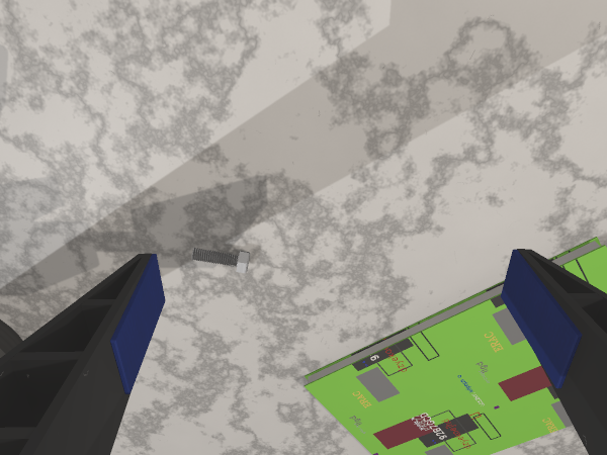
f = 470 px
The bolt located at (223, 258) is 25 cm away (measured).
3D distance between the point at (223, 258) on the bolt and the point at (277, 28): 12 cm.
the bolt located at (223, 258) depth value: 25 cm.
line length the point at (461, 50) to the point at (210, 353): 22 cm.
